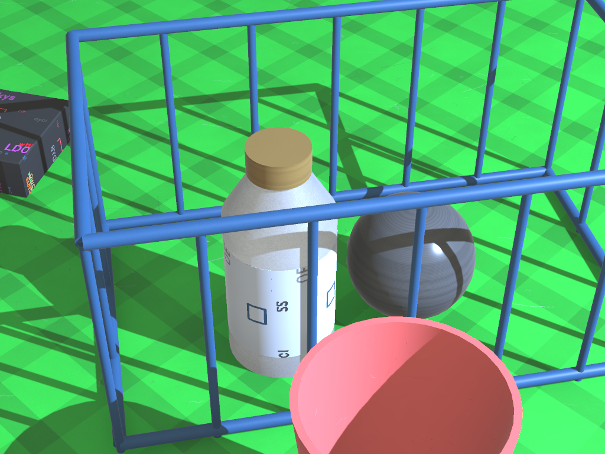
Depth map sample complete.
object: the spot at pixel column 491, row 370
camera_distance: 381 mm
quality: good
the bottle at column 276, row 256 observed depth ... 463 mm
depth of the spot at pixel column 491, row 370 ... 381 mm
